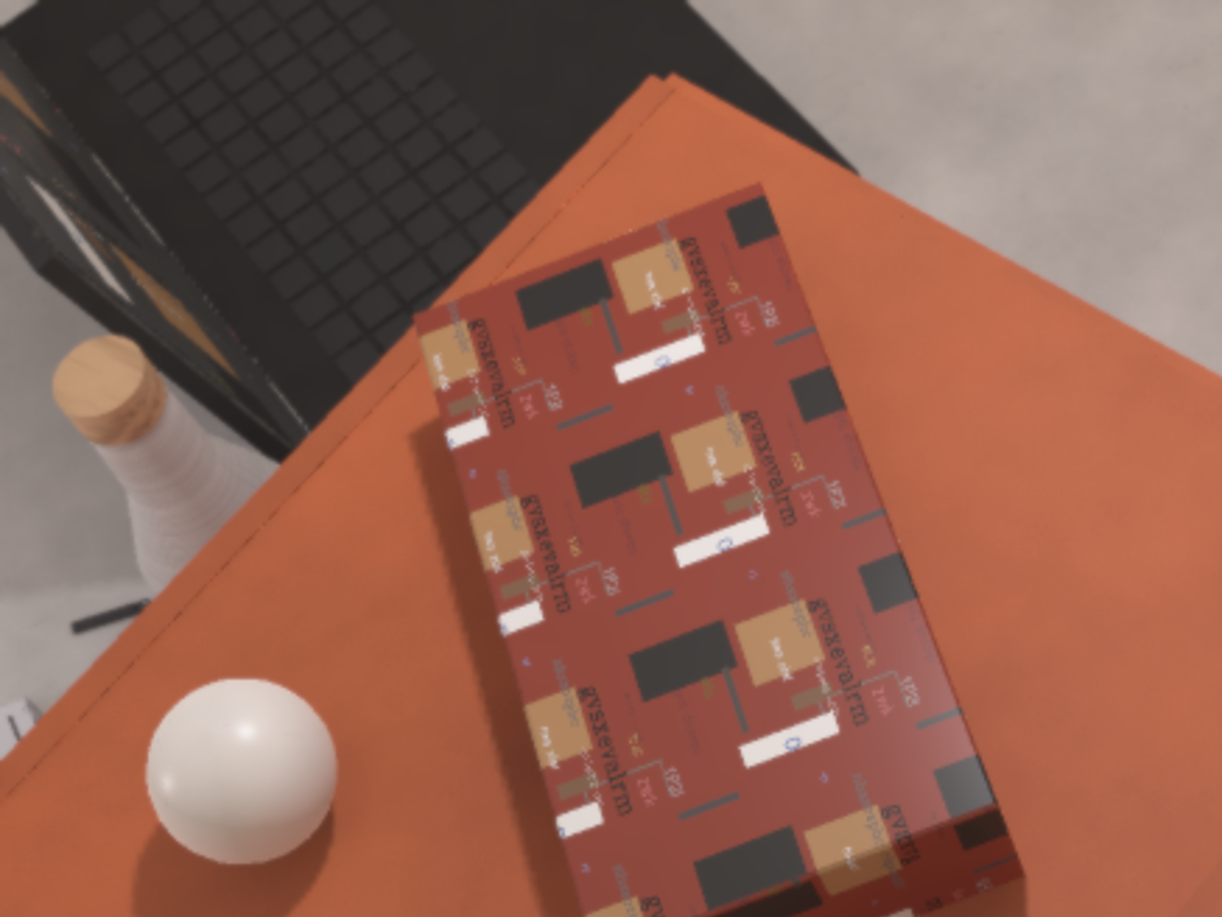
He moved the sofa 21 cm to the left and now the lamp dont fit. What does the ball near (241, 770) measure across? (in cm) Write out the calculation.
Depth ≈ 63.1 cm
Endpoints: (146, 771), (336, 771)
Apparent span = 336 - 146 = 190 px
Focal length ≈ 2780 px
Physical span = depth × apparent span / focal length = 63.1 × 190 / 2780 = 4.3 cm
